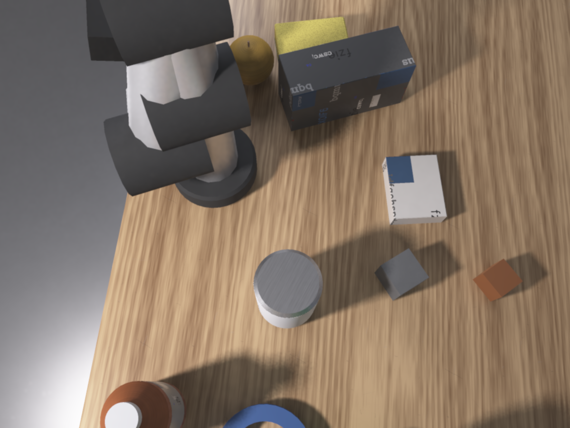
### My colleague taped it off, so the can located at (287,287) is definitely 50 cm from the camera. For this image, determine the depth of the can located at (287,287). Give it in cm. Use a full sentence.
The can located at (287,287) is at a depth of 50 centimeters.

